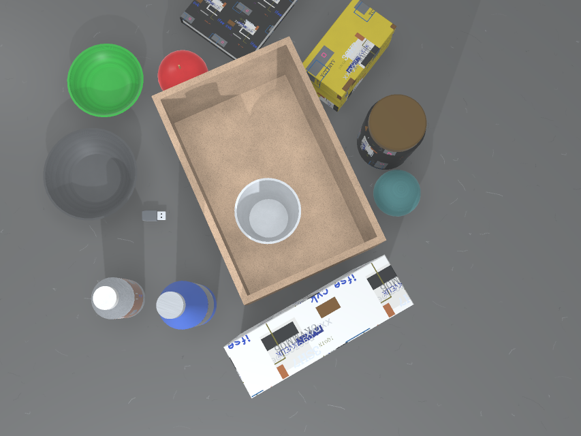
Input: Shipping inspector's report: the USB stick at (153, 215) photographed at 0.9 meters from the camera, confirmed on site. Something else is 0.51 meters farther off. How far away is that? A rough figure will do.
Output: 1.41 meters
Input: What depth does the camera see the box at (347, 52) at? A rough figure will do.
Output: about 0.87 meters
